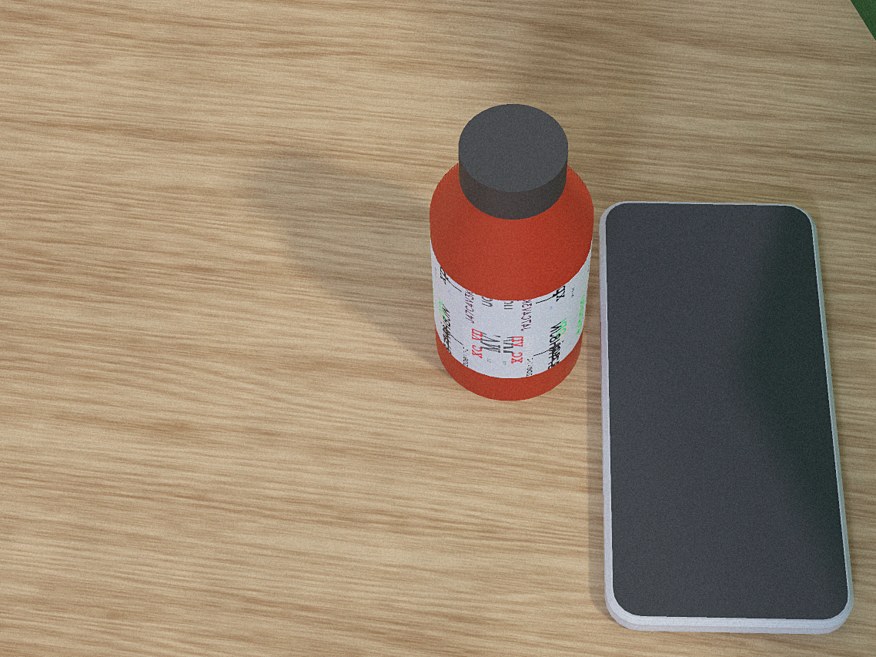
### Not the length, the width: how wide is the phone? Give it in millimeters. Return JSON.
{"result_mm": 72}

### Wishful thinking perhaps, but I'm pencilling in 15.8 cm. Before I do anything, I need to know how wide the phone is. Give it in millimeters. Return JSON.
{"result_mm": 72}

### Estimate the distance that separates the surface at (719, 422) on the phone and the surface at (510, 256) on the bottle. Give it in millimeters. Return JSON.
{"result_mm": 97}

